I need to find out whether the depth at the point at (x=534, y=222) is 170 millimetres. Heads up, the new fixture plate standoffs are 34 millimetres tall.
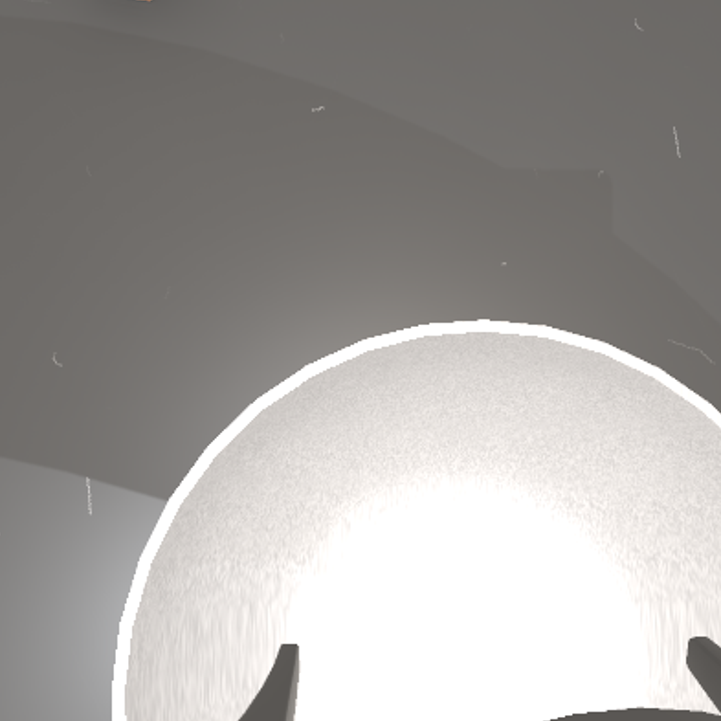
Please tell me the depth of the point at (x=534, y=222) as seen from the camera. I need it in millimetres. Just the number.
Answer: 238
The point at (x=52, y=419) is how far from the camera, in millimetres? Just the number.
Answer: 214
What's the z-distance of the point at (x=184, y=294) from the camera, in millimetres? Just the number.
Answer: 225
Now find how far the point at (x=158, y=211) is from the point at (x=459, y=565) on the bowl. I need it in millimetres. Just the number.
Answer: 163
